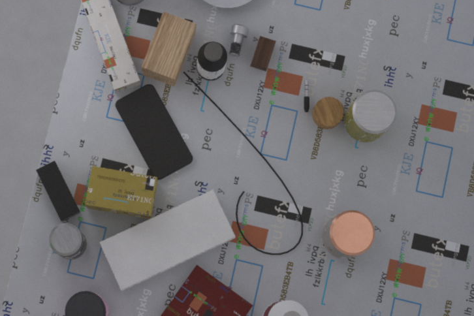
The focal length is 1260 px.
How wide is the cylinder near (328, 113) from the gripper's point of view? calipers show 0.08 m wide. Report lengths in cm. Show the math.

True size ~ 8.0 cm, as given
So the width is 8.0 cm.
